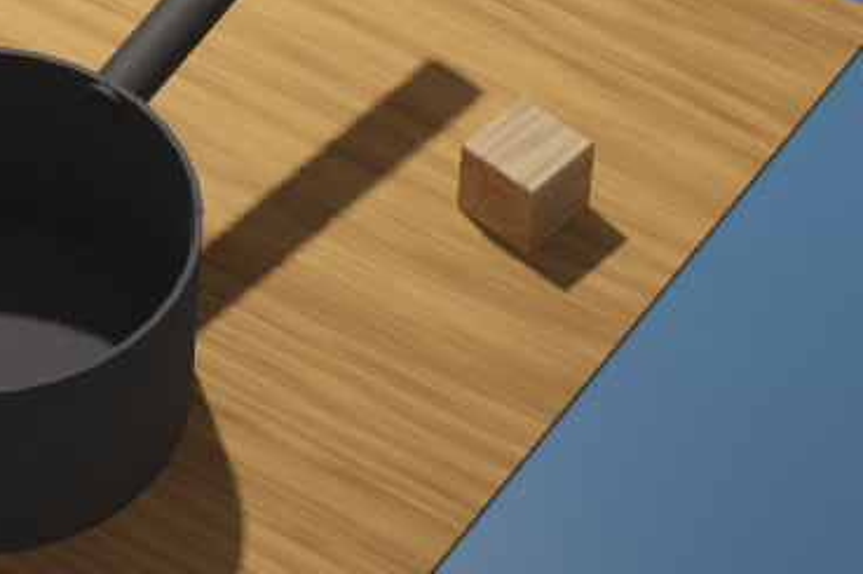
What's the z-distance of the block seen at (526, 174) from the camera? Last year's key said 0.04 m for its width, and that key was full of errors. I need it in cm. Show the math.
True size: about 5.2 cm
Edge pixels: (471, 137), (578, 210)
Apparent size = sqrt((578 - 471)^2 + (210 - 137)^2) = 130 px
Focal length: about 5580 px
Distance from the camera = focal length * true size / apparent size = 5580 * 5.2 / 130 = 223.2 cm
